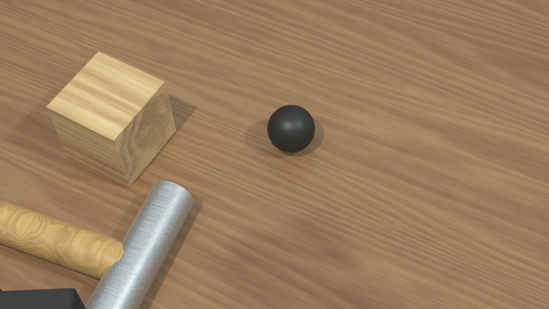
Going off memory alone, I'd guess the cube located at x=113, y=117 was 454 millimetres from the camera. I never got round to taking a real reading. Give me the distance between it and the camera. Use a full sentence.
The scene depth at the cube located at x=113, y=117 is 496 millimetres.
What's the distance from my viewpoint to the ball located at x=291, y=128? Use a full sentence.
The range from the camera to the ball located at x=291, y=128 is 517 millimetres.
